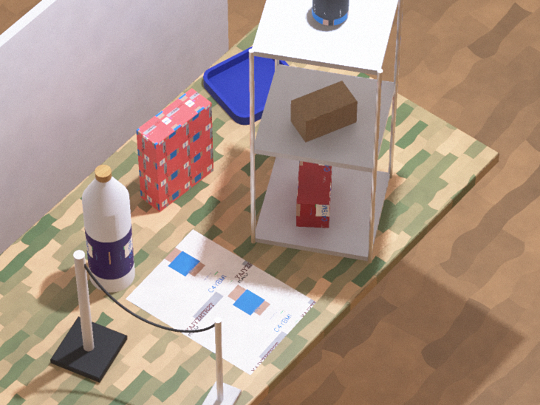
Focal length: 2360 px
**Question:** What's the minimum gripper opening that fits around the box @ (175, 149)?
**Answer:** about 18 cm

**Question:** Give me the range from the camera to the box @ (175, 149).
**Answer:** about 454 cm

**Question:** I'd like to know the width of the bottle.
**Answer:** about 9 cm

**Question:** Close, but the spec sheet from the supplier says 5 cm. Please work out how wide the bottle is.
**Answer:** 5 cm

